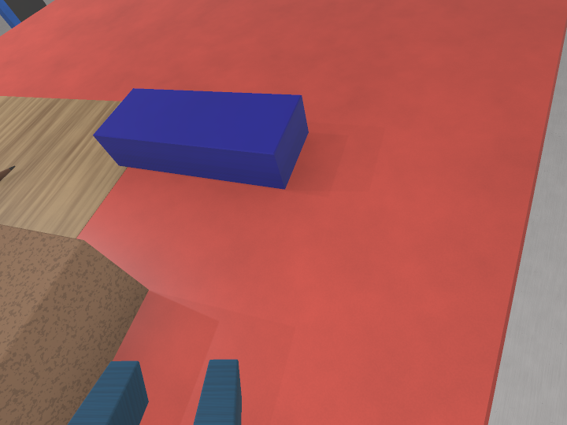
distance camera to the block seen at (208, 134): 249 mm
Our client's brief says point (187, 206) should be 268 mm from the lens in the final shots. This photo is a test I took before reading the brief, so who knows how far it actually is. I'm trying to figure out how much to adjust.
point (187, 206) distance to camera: 265 mm
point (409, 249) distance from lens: 208 mm
